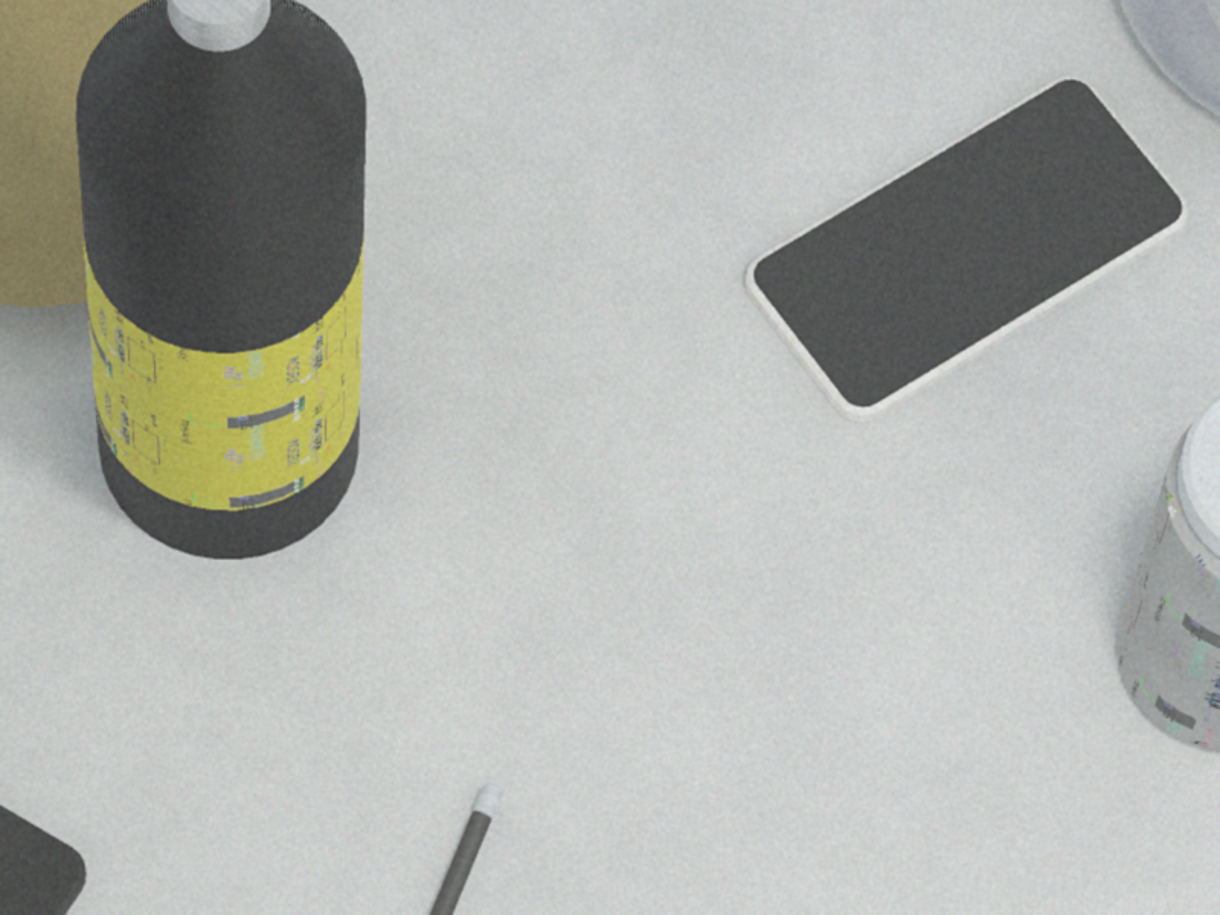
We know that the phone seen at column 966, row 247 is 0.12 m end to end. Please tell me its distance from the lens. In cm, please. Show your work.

True size: about 12.0 cm (given)
Opposite edges: (794, 351), (1138, 142)
Size in the image = sqrt((1138 - 794)^2 + (351 - 142)^2) = 403 px
Focal length: about 5920 px
Distance from the camera = focal length * true size / size in the image = 5920 * 12.0 / 403 = 176.3 cm
